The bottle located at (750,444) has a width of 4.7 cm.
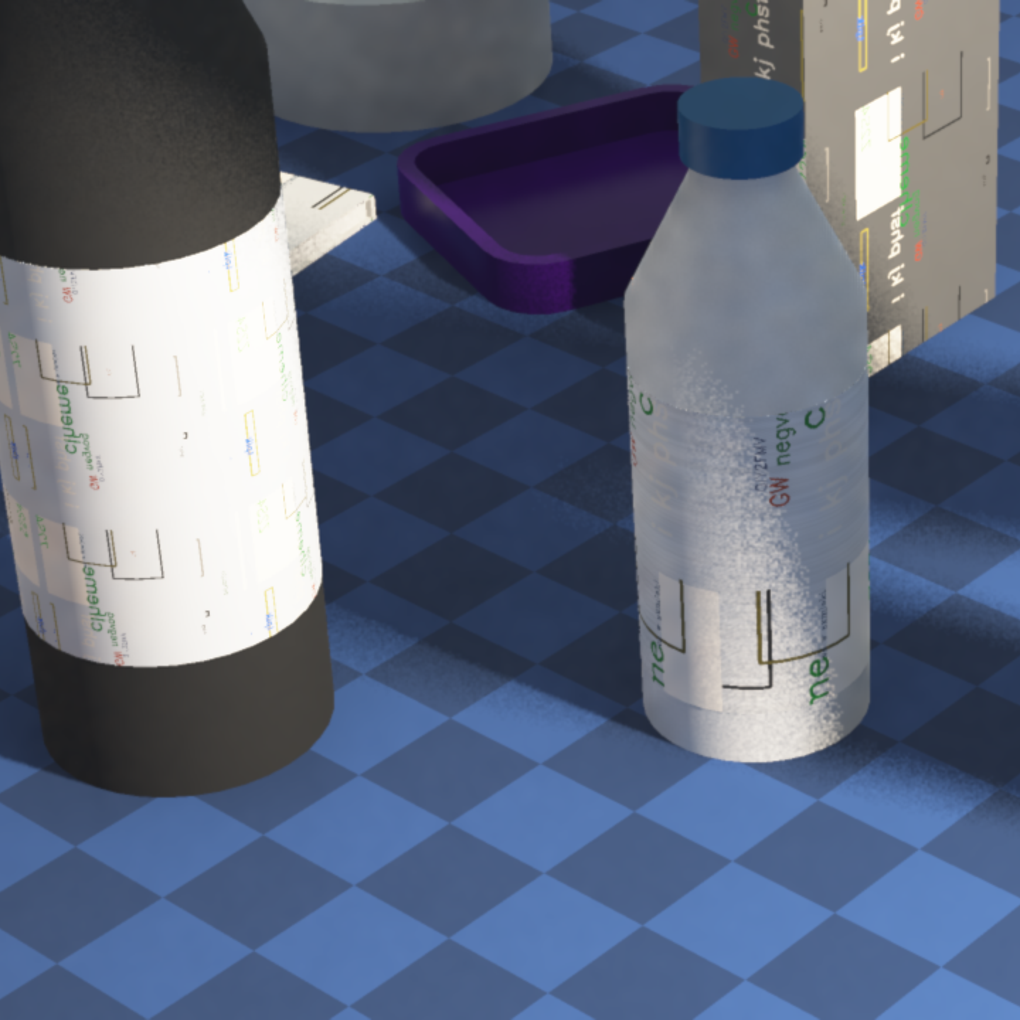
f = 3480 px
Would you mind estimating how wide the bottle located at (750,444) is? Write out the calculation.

Actual size = 4.7 cm (your figure)
There's nothing to calculate: the width is 4.7 cm.
